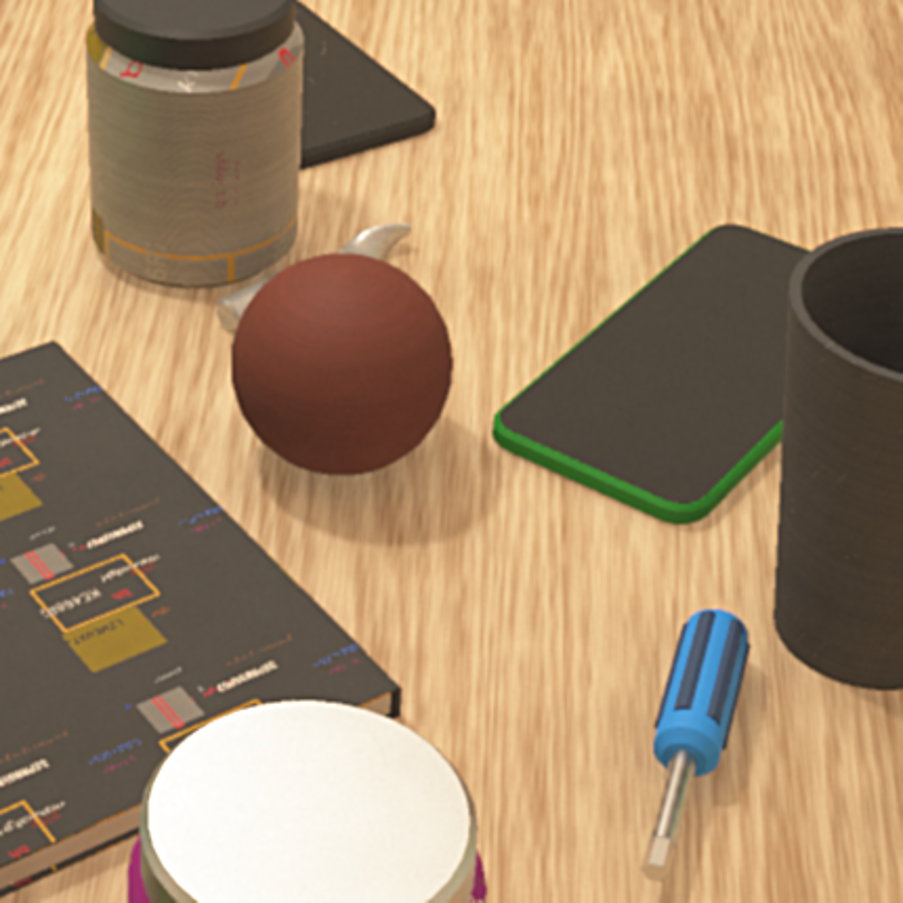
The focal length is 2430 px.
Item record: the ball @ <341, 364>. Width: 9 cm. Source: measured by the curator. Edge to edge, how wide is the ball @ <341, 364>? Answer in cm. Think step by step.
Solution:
Real span = 9.0 cm (as stated)
Answer: 9.0 cm
